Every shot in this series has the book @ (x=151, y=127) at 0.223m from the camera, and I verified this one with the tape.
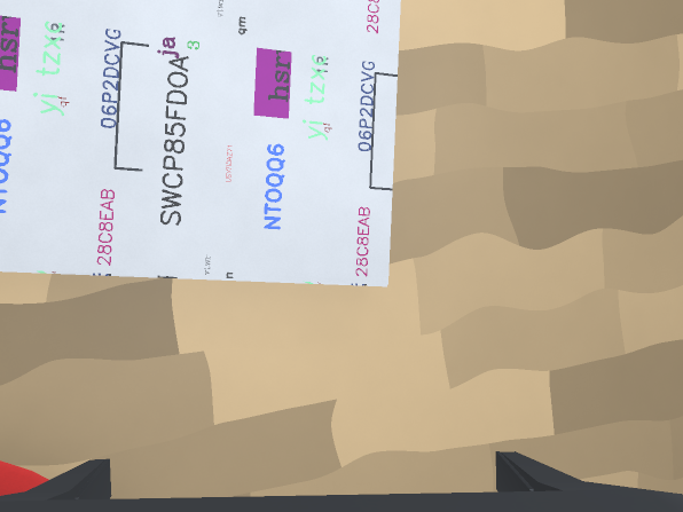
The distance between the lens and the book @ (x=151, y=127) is 0.223m.
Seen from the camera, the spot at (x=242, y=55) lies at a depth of 0.234m.
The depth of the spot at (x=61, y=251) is 0.212m.
